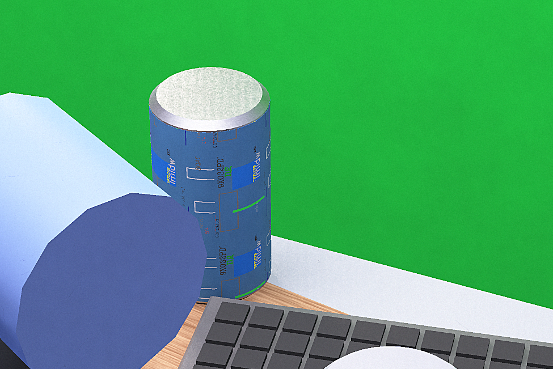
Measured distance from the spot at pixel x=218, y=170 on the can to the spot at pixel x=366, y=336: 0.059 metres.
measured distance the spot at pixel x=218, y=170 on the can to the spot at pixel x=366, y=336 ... 0.059 metres
